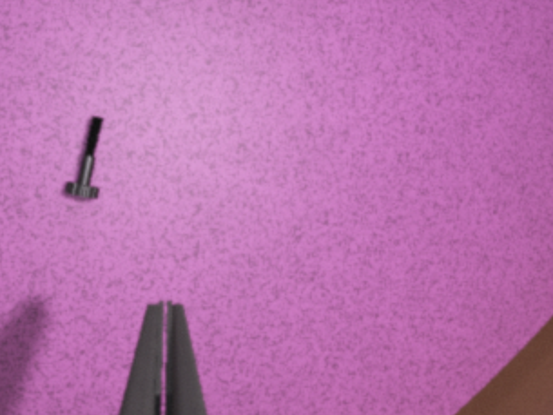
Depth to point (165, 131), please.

304mm

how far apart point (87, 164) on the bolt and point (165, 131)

51mm

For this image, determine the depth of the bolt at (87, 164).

276mm

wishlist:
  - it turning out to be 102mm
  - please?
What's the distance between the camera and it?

276mm

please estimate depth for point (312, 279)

344mm

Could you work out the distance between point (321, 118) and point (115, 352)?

193mm

